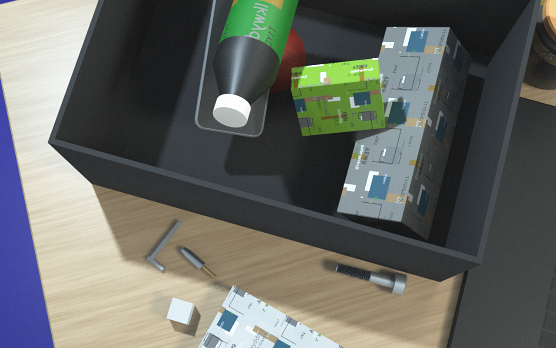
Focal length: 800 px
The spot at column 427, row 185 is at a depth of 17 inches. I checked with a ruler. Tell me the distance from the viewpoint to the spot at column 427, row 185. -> Along the camera's viewing axis, the spot at column 427, row 185 is 17 inches out.
